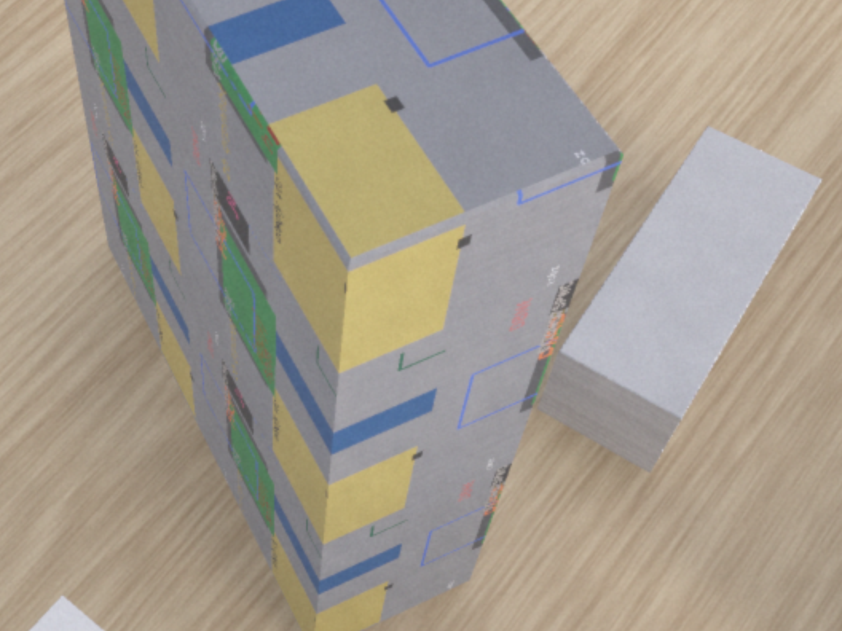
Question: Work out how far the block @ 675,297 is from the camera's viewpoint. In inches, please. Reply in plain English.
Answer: Estimated at 16.1 in.

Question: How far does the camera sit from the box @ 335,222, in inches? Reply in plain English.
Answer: Somewhere near 8.7 in.

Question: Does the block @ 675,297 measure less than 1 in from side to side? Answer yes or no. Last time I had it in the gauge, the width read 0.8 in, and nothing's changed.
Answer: yes

